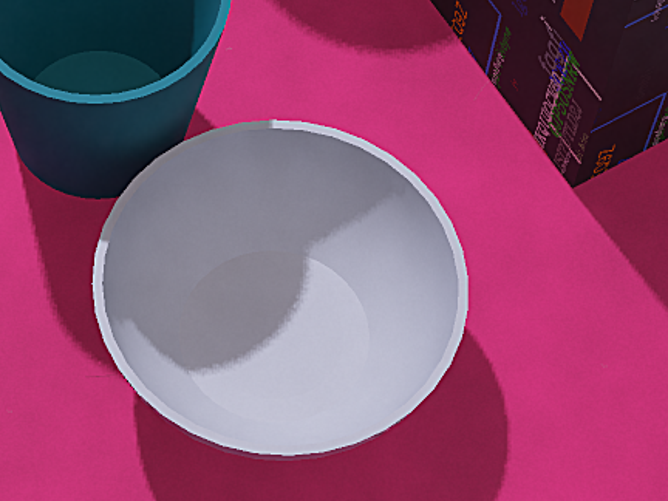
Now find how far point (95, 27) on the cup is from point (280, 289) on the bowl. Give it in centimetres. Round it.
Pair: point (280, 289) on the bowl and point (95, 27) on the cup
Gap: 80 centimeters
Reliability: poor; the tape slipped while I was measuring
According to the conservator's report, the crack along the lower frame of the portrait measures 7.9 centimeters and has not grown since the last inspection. The distance from point (280, 289) on the bowl to point (95, 27) on the cup is 11 centimeters.
